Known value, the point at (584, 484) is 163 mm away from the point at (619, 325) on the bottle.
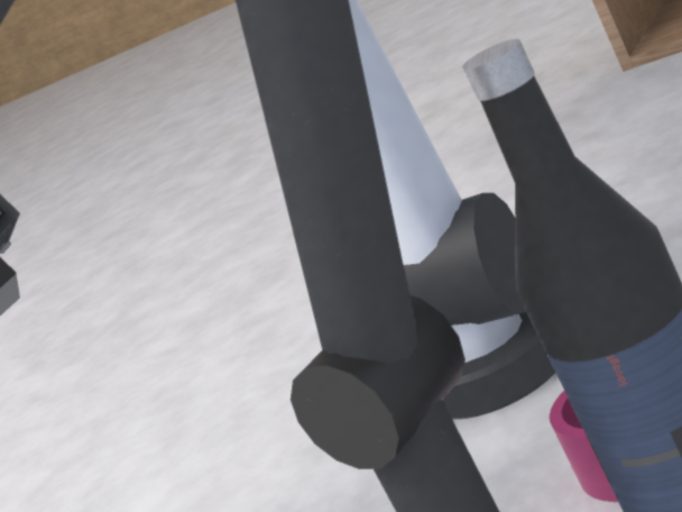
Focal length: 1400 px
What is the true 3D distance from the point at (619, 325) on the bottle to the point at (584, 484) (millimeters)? I get 163 mm.
